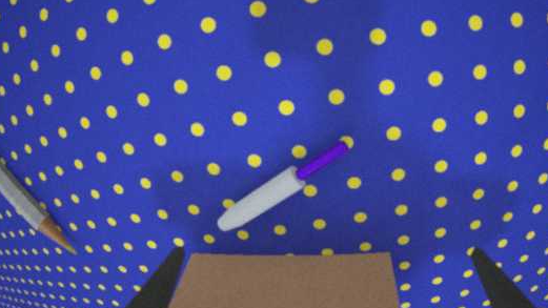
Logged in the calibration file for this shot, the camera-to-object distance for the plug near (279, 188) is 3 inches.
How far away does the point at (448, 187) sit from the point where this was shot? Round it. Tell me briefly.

Depth: 3 inches.

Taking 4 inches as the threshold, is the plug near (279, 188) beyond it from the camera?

No.

